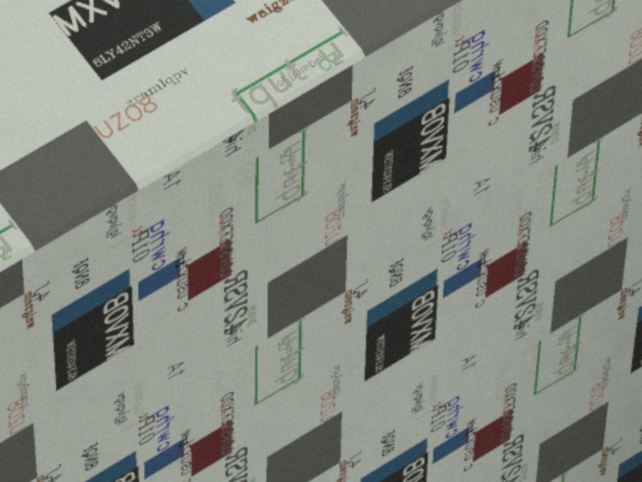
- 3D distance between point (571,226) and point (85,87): 11 centimetres
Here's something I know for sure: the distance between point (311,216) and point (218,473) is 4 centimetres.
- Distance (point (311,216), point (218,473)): 4 centimetres
